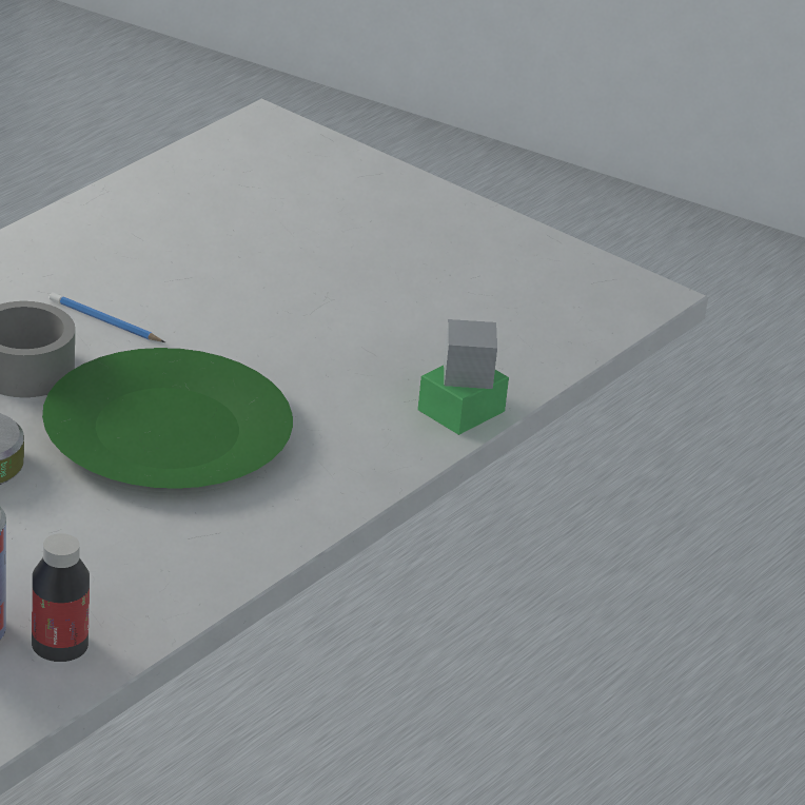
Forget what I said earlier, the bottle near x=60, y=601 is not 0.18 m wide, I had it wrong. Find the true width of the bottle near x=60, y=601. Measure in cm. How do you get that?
Depth ≈ 233.4 cm
Endpoints: (32, 597), (89, 597)
Apparent size = 89 − 32 = 57 px
Focal length ≈ 2820 px
True size = depth × apparent size / focal length = 233.4 × 57 / 2820 = 4.7 cm
